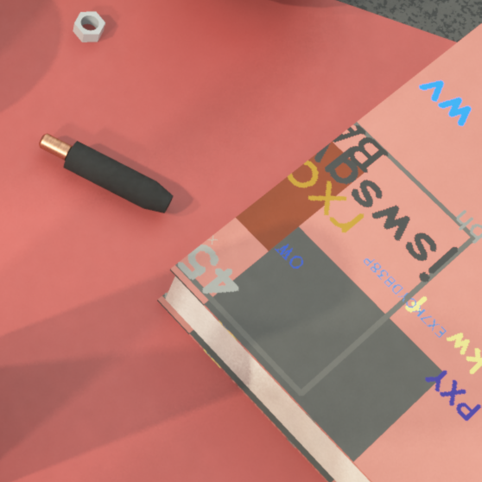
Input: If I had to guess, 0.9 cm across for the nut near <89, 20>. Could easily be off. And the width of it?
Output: Around 1.1 cm across.
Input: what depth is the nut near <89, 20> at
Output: The nut near <89, 20> sits about 44.3 cm away.
